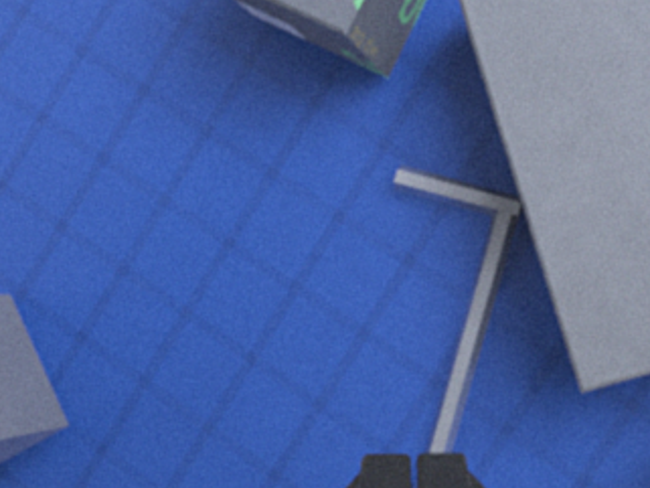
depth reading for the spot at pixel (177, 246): 27.3cm
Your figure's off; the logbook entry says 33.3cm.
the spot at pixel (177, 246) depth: 33.3cm
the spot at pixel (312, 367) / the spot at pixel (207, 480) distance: 4.9cm
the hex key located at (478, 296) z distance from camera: 29.8cm
